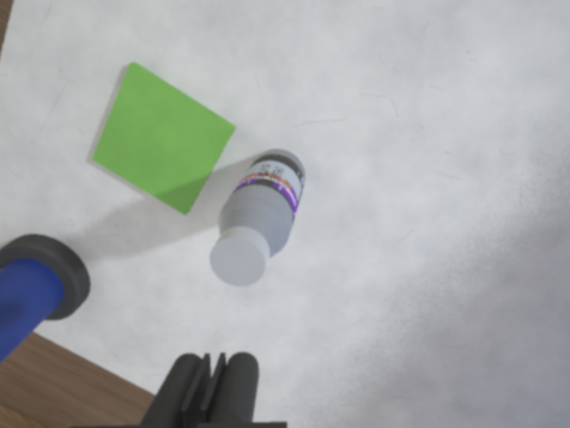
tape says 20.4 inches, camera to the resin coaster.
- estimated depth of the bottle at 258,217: 9.3 inches
